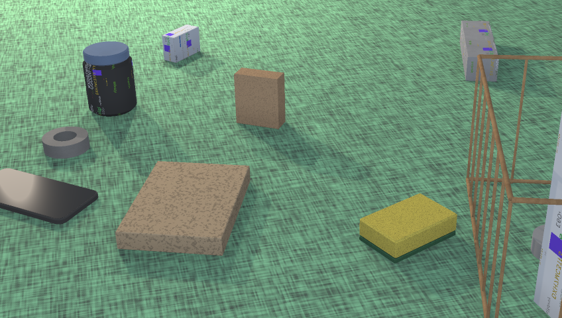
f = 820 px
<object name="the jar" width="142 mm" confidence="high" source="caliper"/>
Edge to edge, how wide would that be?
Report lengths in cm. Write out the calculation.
True size ≈ 14.2 cm (your figure)
So the width is 14.2 cm.
